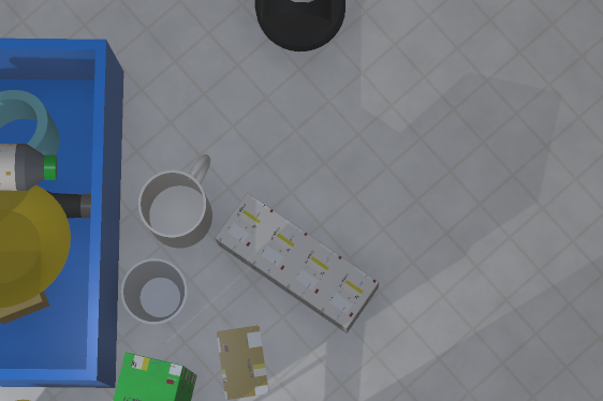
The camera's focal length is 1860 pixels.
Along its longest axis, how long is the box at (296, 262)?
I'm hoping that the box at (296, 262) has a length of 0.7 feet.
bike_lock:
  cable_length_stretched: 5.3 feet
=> 0.6 feet
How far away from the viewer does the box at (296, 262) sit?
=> 7.4 feet
